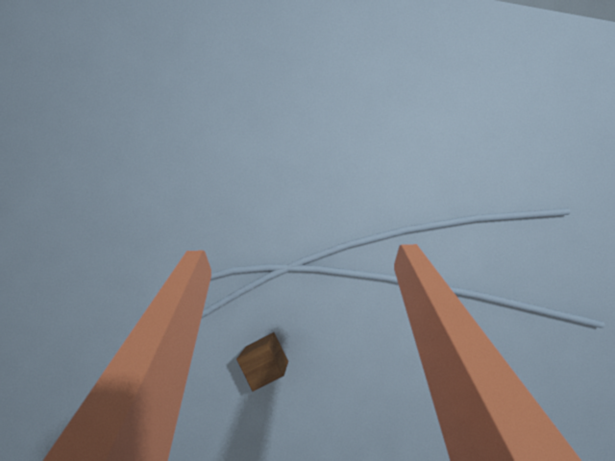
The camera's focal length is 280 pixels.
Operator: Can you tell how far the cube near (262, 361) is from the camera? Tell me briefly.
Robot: Maybe 24.2 cm.
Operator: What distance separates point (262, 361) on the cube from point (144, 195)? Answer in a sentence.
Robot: My estimate is 20.3 cm.
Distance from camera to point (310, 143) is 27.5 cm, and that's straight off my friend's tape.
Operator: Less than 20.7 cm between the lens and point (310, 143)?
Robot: no
